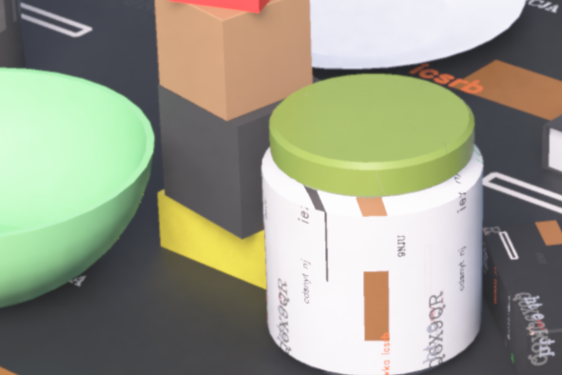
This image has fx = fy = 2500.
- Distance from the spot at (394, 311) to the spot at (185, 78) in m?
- approx. 0.137 m
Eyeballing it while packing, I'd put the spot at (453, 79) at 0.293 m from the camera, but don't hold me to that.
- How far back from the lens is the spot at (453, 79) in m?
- approx. 1.206 m
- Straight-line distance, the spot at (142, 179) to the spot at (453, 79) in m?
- approx. 0.24 m
